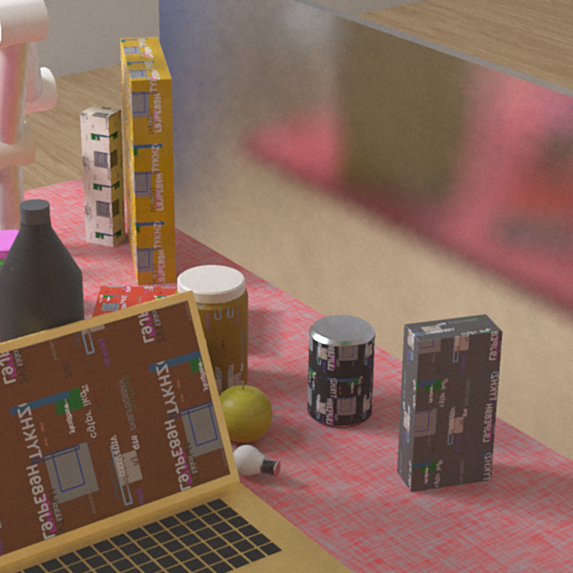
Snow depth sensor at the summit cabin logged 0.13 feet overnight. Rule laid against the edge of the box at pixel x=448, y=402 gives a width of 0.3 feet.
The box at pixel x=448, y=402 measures 0.3 feet across.
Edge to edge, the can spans 0.2 feet.
